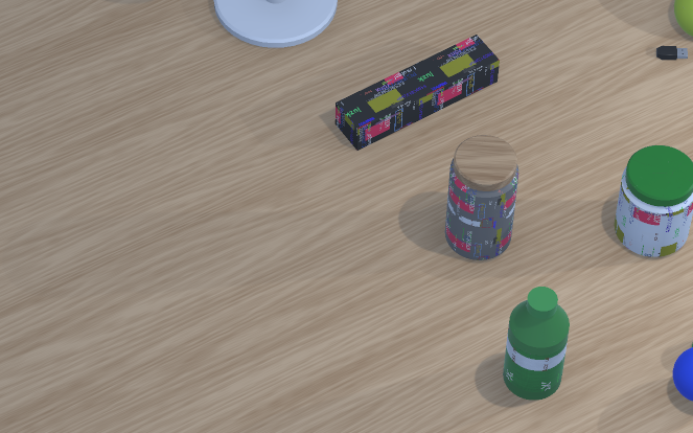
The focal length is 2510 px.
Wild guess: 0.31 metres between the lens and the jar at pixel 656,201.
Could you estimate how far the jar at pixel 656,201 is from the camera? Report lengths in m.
Roughly 2.59 metres.
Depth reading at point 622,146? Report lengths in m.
Roughly 2.76 metres.
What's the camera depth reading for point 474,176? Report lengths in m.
Roughly 2.56 metres.
